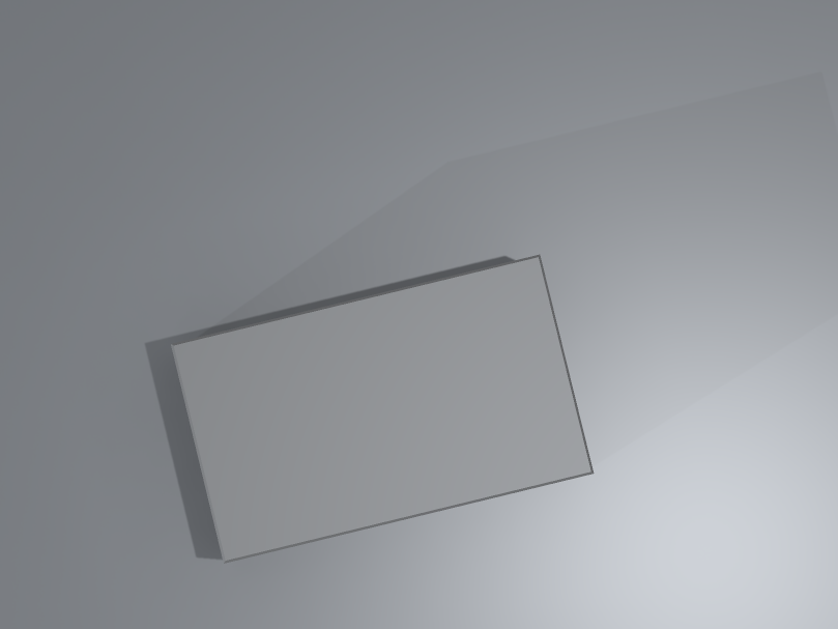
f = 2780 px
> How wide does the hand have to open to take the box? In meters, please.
approximately 0.07 metres
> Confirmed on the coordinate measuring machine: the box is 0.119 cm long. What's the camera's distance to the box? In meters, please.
approximately 0.867 metres
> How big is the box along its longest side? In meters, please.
About 0.119 metres, going by the photo. Is 0.119 cm a typo?
